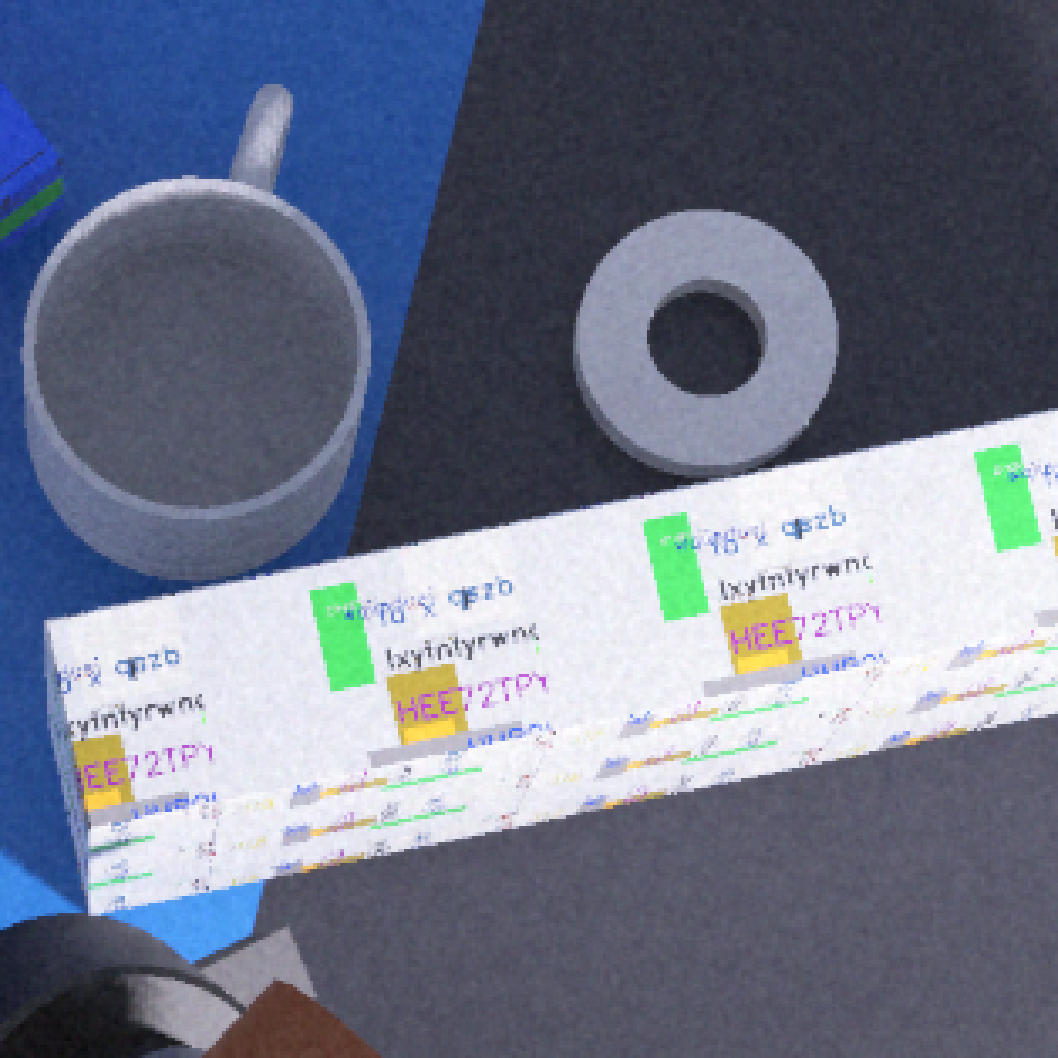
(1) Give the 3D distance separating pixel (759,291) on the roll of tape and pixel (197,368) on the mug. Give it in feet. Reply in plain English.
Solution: It comes to 0.5 ft.
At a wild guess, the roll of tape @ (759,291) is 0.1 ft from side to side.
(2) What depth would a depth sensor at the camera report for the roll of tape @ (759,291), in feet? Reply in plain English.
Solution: About 6.4 ft.
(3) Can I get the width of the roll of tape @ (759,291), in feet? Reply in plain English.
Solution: About 0.2 ft.
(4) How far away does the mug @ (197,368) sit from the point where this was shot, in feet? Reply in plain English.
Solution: It's roughly 6.5 ft from the lens.
